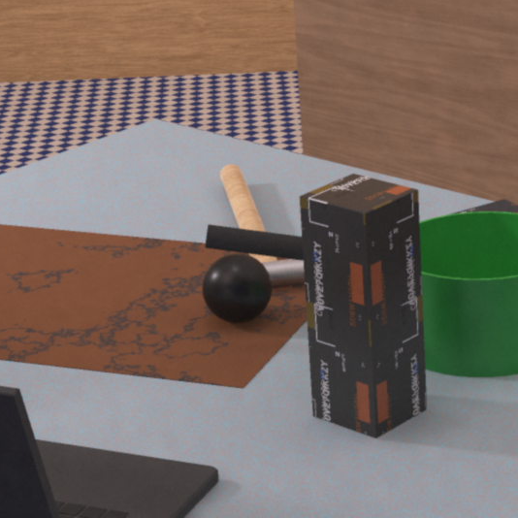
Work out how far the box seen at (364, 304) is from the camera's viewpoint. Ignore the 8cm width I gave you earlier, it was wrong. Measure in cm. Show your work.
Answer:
Physical size ≈ 9.7 cm
Endpoints: (307, 308), (422, 303)
Apparent size = √((422 − 307)² + (308 − 303)²) = 115 px
Focal length ≈ 2020 px
Depth = focal length × physical size ÷ apparent size = 2020 × 9.7 ÷ 115 = 170.4 cm
